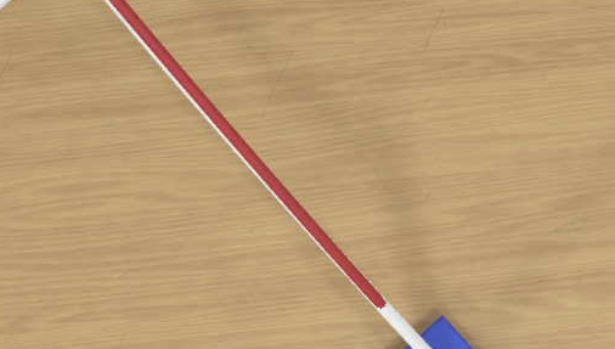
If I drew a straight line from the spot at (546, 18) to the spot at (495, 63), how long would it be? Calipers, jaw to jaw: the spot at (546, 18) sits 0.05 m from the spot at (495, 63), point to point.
0.05 m
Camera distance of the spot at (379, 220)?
approximately 1.36 m
